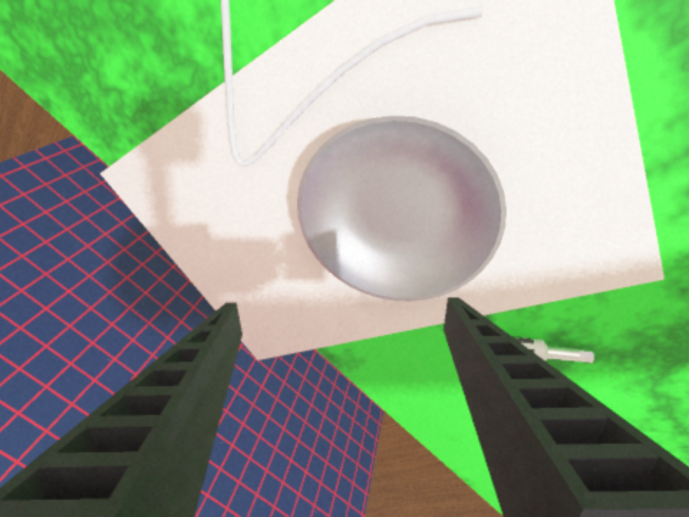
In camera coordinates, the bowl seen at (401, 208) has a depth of 10.4 inches.
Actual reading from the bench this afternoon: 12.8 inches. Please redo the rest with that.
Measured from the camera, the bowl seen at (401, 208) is 12.8 inches away.
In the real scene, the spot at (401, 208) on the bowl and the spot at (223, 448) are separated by 25.9 inches, point to point.
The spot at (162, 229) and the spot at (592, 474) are 17 inches apart.
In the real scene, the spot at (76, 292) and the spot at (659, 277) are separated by 33.3 inches, point to point.
